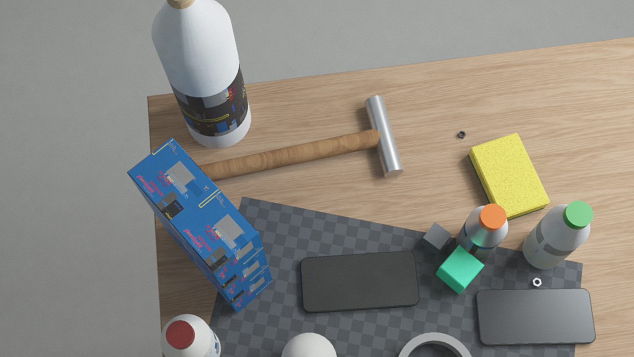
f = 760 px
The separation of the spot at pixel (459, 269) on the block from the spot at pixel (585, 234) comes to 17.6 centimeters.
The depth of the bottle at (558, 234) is 98.9 centimeters.
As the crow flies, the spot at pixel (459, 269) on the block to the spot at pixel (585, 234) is 17.6 centimeters.
